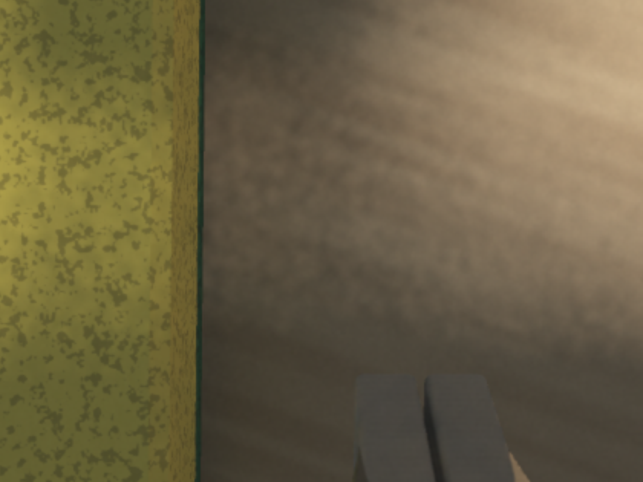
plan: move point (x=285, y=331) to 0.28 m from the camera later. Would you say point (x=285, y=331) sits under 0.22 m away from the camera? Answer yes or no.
yes
